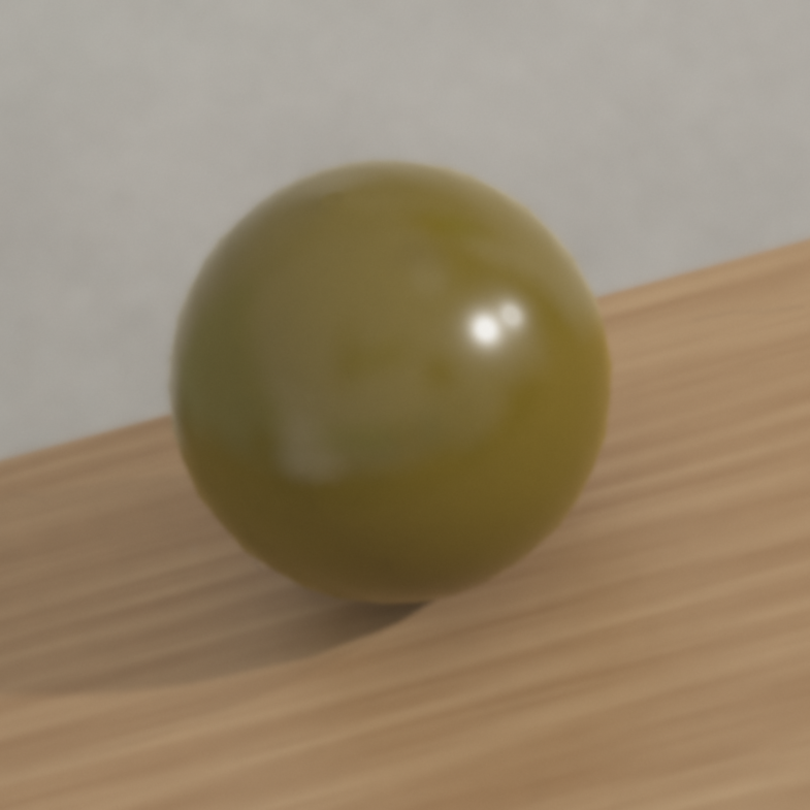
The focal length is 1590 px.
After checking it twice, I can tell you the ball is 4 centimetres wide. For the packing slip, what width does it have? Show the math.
Real size ≈ 4.0 cm (from the question)
Answer: 4.0 cm
